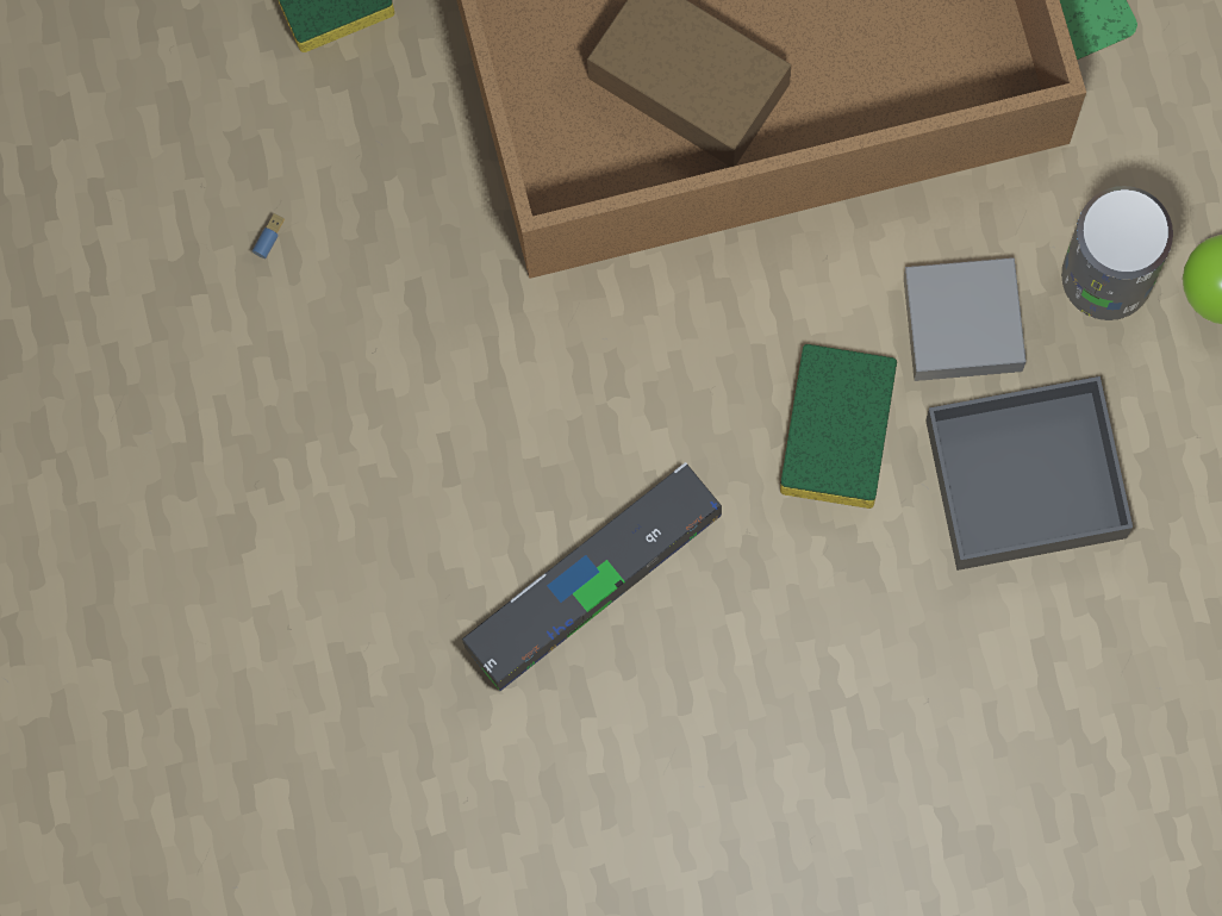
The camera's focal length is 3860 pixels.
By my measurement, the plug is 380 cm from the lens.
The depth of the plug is 380 cm.
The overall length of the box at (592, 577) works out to 28 cm.
